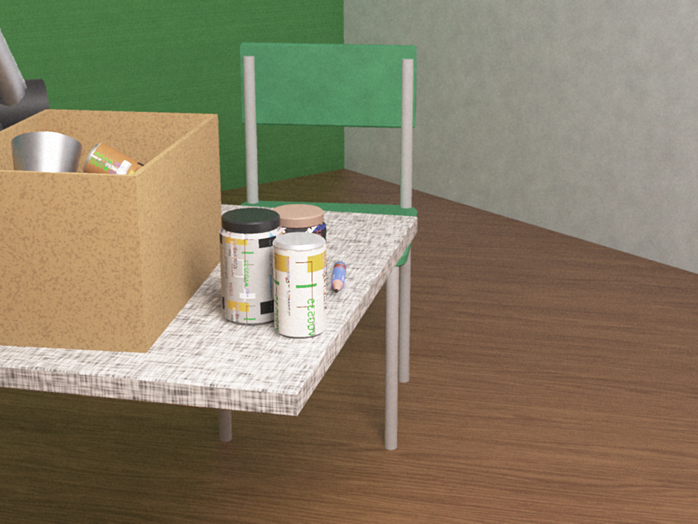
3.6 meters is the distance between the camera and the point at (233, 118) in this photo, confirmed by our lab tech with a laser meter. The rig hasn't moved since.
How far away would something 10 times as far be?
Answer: 36 meters
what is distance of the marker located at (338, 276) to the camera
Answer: 1.2 meters
